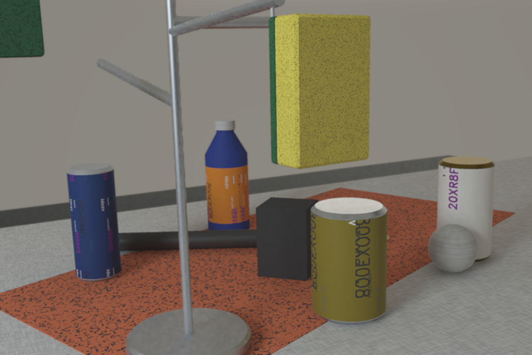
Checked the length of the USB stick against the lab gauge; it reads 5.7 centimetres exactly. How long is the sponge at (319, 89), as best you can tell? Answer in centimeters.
about 9.3 centimeters
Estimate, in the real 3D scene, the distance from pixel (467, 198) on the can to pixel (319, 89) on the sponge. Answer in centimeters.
about 42.1 centimeters
